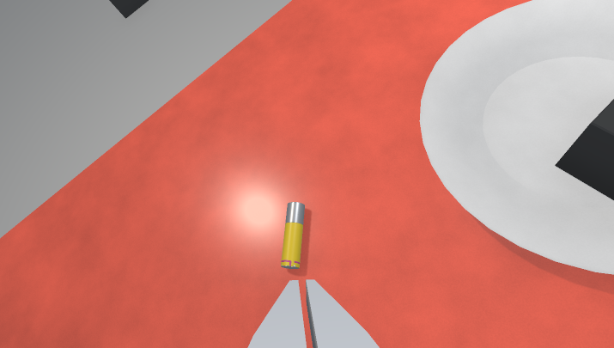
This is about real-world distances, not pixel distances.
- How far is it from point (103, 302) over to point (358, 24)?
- ~35.5 centimetres.
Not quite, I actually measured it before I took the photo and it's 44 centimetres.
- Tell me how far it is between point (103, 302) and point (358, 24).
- 44 centimetres.
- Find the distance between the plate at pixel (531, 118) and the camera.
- ~33.4 centimetres.
